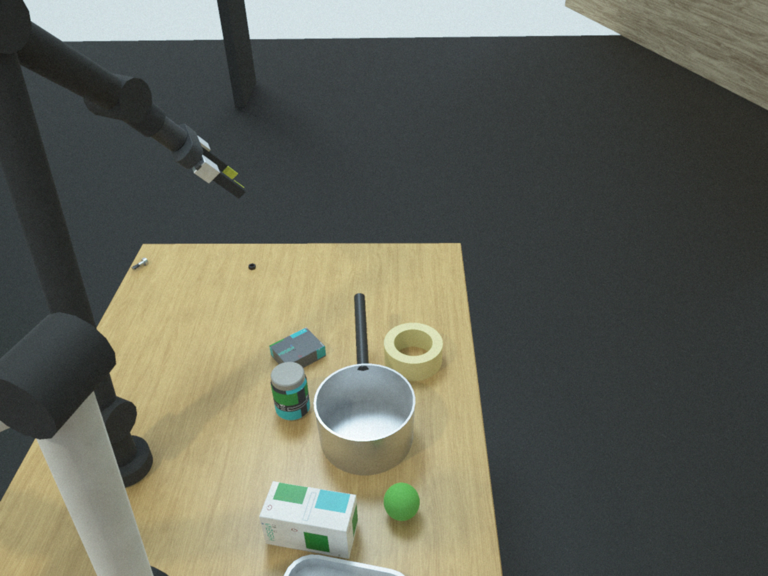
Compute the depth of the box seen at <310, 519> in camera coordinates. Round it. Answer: 92 cm.
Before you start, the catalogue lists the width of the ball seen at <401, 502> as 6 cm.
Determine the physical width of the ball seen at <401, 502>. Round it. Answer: 6 cm.
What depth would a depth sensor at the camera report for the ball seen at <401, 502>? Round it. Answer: 106 cm.
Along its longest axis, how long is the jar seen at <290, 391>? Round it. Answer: 11 cm.
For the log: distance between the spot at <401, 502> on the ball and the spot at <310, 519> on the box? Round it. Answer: 15 cm.
